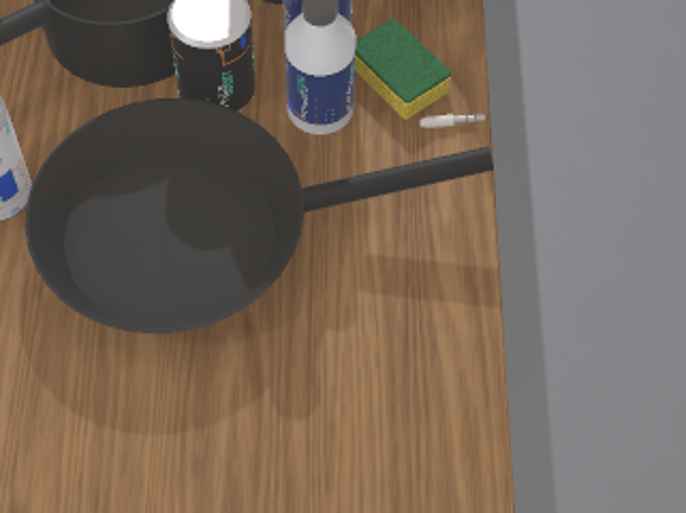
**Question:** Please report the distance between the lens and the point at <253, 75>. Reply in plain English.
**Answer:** Estimated at 1248 millimeters.

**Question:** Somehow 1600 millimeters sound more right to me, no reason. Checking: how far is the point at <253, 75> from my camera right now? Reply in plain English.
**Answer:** That's 1248 millimeters.

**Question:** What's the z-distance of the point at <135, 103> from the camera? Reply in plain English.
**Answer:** Close to 1211 millimeters.

